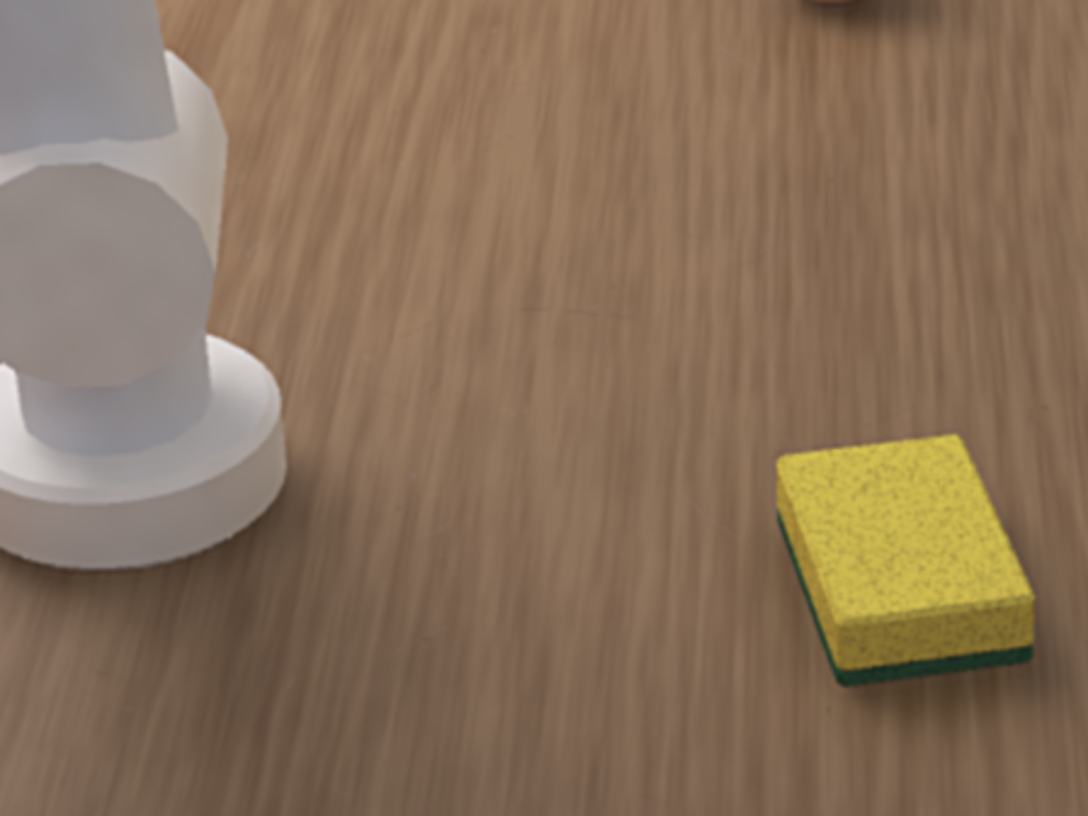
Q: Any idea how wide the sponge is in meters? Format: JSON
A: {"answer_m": 0.07}
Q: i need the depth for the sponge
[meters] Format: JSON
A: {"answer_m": 1.25}
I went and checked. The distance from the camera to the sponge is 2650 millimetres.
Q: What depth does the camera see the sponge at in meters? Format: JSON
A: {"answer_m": 2.65}
